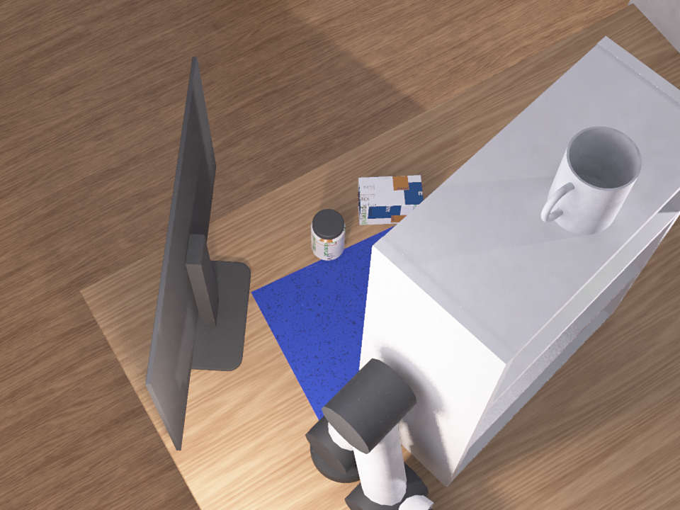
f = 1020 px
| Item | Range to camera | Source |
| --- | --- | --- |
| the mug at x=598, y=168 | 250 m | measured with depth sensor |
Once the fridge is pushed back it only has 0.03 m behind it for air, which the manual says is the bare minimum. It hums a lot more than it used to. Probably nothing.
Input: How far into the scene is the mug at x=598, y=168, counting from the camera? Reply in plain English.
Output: Roughly 1.31 m. The 250 m figure must have the wrong number or unit.
